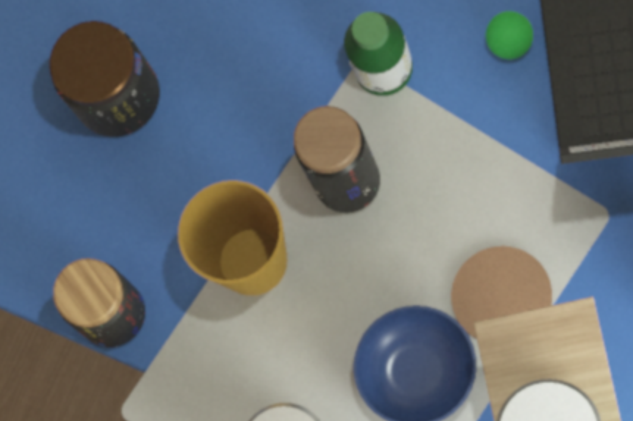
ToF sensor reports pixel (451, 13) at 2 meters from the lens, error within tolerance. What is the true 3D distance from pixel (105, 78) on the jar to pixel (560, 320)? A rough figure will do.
roughly 0.4 meters
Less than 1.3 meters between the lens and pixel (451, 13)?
no
